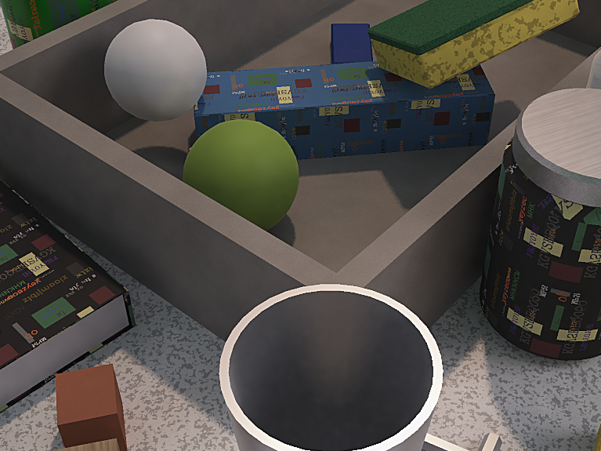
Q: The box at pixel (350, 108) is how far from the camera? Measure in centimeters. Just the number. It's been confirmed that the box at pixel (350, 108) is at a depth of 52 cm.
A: 52
